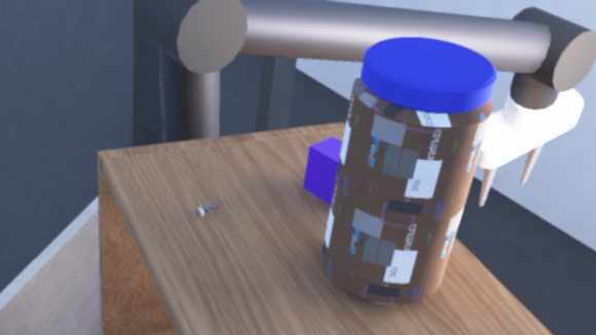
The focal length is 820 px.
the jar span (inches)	6.2
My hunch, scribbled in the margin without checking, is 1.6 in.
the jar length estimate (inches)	6.2
